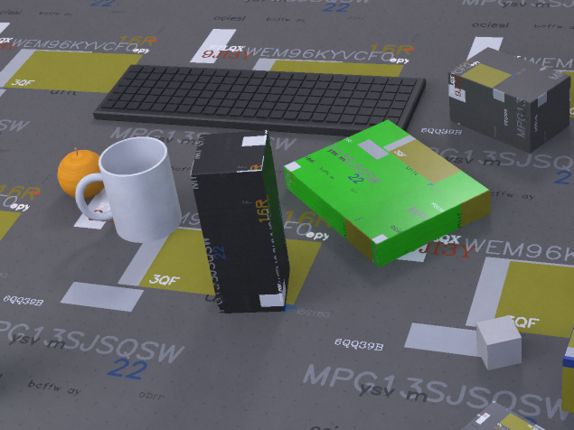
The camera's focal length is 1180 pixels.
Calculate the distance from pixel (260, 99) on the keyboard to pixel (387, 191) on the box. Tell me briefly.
About 0.3 m apart.
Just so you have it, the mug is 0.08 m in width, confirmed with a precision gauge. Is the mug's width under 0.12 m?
yes
